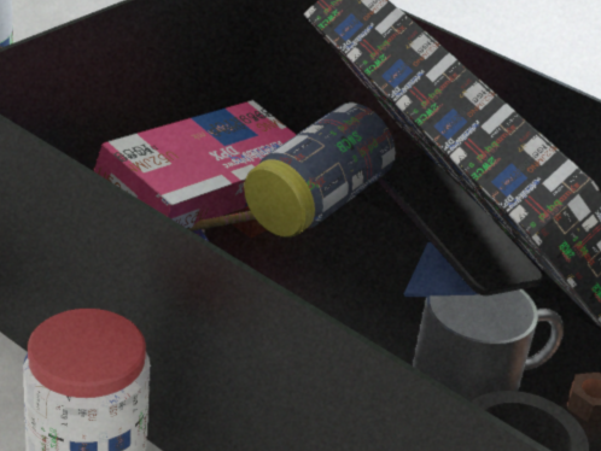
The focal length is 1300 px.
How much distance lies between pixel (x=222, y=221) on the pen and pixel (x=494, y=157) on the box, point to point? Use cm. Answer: roughly 34.1 cm
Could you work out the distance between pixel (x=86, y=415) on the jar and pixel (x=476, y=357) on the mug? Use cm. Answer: Close to 32.2 cm.
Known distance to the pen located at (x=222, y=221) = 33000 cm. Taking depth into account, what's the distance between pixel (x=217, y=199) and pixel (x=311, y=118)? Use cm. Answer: Around 23.3 cm.
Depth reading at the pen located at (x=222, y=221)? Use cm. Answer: About 113.7 cm, going by the photo. Is 33000 cm a typo?
